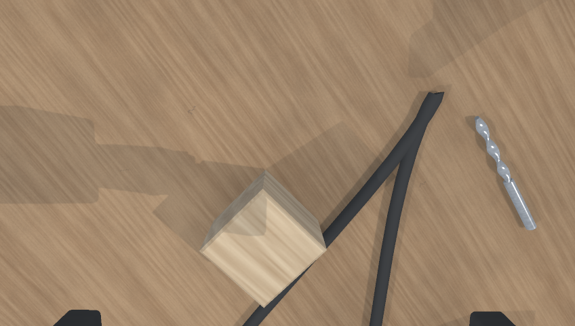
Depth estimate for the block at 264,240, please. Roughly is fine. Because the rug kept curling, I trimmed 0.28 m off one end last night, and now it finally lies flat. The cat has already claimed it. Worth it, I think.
0.16 m

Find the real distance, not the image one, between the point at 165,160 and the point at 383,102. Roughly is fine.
0.12 m

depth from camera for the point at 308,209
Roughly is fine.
0.2 m

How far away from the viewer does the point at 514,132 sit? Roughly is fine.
0.19 m

